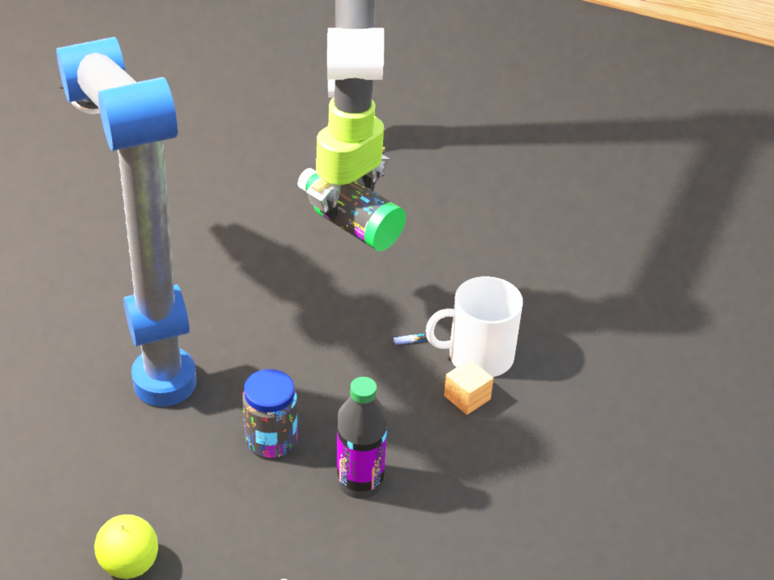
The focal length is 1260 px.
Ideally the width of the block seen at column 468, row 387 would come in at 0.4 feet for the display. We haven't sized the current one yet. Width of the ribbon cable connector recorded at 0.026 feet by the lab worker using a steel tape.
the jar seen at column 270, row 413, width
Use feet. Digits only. 0.2
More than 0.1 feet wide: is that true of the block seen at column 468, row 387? Yep.
